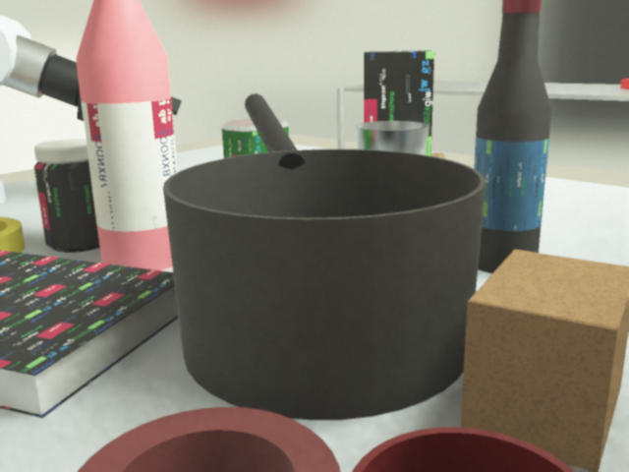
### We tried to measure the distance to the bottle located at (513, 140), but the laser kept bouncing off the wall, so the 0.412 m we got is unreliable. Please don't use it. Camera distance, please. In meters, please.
Measured from the camera, the bottle located at (513, 140) is 0.511 m away.

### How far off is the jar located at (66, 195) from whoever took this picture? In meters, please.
The range from the camera to the jar located at (66, 195) is 0.605 m.

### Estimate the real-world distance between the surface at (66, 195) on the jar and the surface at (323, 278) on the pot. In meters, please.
The 3D distance between the surface at (66, 195) on the jar and the surface at (323, 278) on the pot comes to 0.379 m.

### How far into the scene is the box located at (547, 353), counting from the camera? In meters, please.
The camera is separated from the box located at (547, 353) by 0.297 m.

